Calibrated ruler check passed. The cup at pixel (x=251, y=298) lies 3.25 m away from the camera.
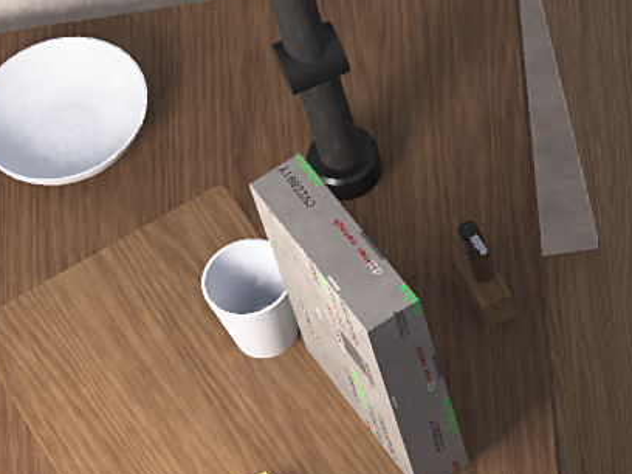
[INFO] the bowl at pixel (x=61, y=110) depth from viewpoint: 3.41 m
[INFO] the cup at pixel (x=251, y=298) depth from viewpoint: 3.25 m
